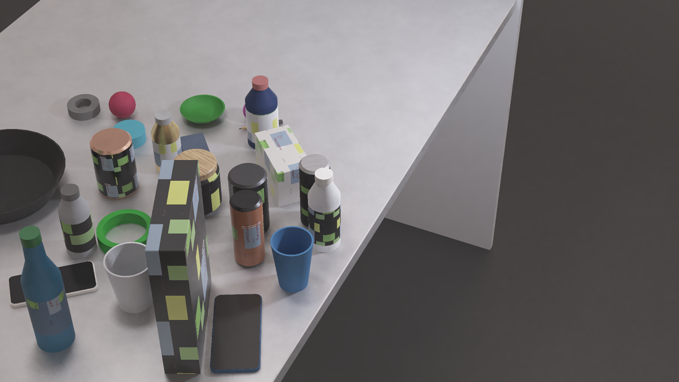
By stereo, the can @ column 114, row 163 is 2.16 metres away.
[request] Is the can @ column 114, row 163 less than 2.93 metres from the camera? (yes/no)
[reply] yes
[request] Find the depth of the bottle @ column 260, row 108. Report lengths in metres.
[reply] 2.26 metres
